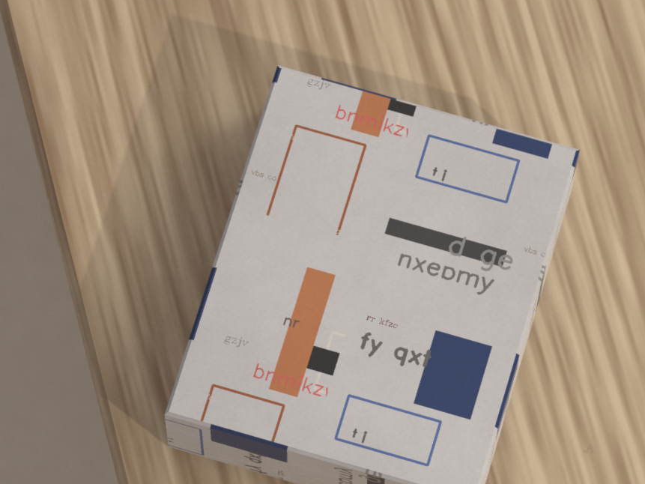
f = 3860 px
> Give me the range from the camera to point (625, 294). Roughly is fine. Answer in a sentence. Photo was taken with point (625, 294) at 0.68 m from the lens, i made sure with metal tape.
The camera is separated from point (625, 294) by 0.68 m.
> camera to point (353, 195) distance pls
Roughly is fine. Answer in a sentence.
The distance between the lens and point (353, 195) is 0.66 m.
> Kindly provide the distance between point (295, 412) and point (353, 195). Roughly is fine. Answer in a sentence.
The direct distance between point (295, 412) and point (353, 195) works out to 0.04 m.
